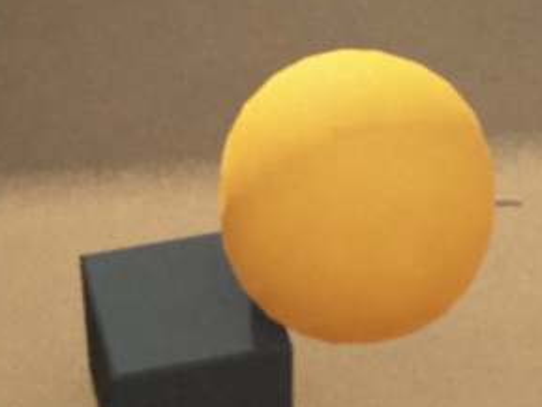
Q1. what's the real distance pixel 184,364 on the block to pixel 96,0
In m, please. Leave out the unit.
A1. 0.238

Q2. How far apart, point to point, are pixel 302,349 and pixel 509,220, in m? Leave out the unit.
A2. 0.09

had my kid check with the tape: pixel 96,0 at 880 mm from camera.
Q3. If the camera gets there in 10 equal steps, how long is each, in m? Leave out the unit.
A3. 0.088

